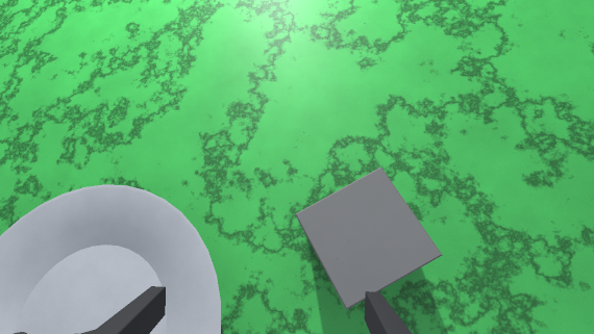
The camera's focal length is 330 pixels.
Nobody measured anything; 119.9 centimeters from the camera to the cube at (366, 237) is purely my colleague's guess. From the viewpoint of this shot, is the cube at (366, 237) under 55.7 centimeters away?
yep

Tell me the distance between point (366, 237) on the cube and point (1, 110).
36.7 centimeters

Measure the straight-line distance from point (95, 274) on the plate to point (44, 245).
4.8 centimeters

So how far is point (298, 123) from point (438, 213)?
12.5 centimeters

